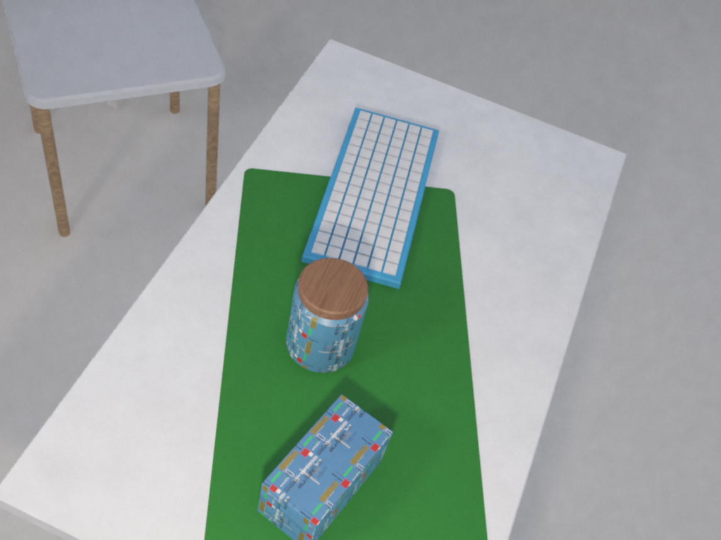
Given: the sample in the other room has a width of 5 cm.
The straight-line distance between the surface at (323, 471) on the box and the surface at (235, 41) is 212 cm.
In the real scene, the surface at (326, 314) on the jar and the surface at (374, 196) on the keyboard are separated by 30 cm, point to point.
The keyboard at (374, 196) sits 118 cm from the camera.
